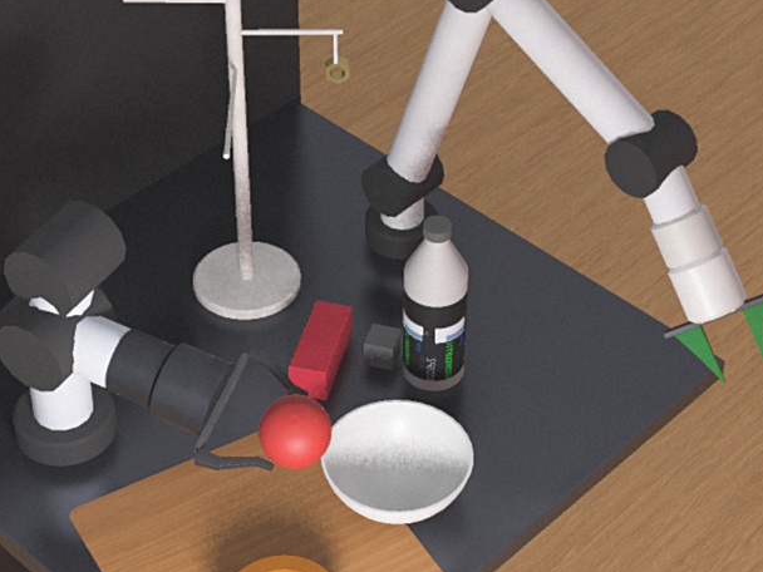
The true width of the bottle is 0.07 metres.
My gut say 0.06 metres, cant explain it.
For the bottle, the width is 0.07 metres.
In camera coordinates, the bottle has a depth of 2.08 metres.
